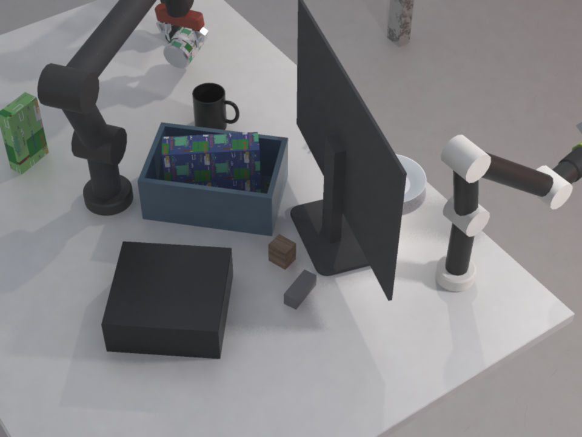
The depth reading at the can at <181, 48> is 2.63m.
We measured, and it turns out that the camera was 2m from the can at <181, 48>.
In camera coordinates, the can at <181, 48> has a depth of 2m.
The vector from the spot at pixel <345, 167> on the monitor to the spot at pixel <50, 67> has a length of 0.48m.
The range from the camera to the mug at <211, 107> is 1.92m.
